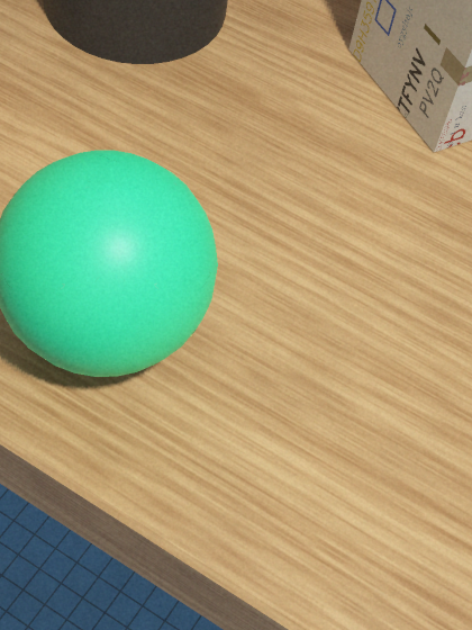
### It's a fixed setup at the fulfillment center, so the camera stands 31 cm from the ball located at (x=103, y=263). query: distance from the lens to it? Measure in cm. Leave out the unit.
31

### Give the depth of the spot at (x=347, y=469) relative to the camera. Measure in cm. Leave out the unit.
35.1

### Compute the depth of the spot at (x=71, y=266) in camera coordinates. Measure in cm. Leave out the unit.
31

